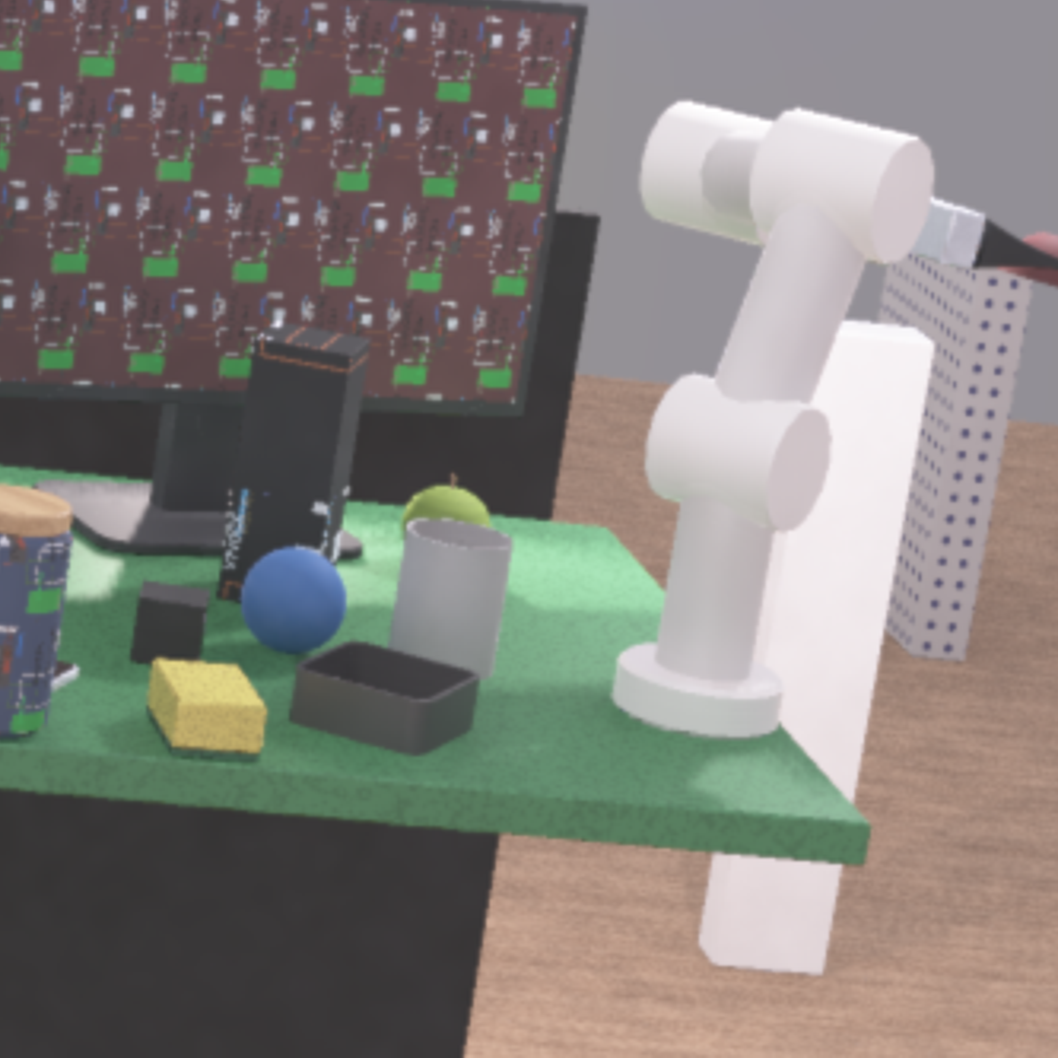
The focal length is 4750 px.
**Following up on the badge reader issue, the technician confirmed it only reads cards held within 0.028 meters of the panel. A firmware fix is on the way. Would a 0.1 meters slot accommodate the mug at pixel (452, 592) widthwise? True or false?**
true

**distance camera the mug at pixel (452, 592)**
Depth: 3.25 meters.

